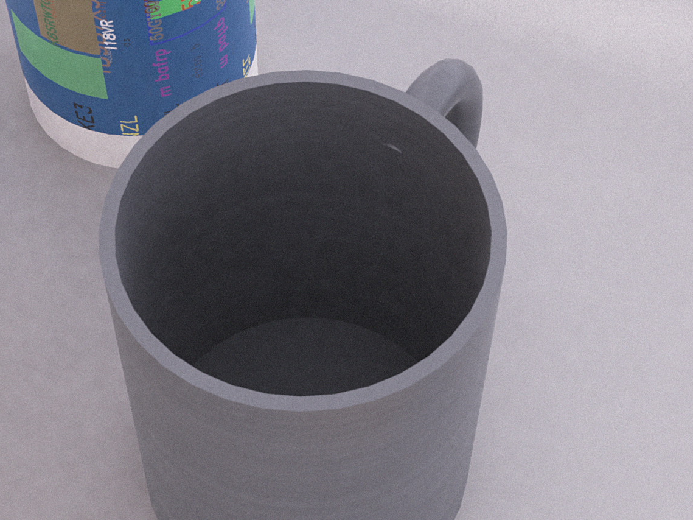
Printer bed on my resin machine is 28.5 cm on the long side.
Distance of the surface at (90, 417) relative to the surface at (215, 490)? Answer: About 7.8 cm.
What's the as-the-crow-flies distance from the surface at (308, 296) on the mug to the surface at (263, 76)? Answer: About 8.4 cm.
